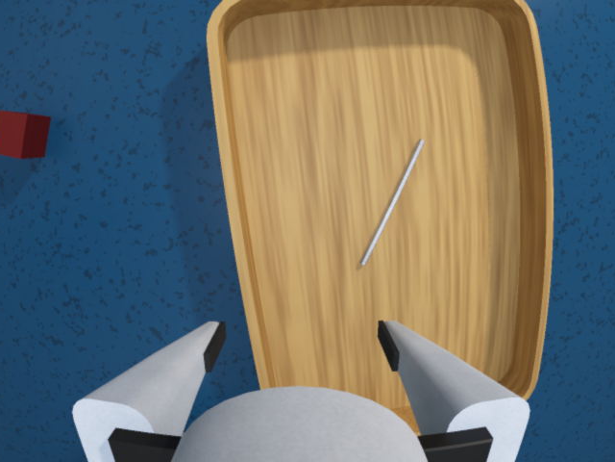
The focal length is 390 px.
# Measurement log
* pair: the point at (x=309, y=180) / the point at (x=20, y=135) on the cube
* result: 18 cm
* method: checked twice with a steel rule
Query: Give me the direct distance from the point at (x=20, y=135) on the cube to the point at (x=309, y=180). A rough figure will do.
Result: 18 cm.
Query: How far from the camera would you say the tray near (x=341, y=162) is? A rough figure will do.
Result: 22 cm.
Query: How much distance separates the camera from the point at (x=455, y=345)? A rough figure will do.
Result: 25 cm.
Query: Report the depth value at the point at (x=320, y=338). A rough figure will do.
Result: 24 cm.
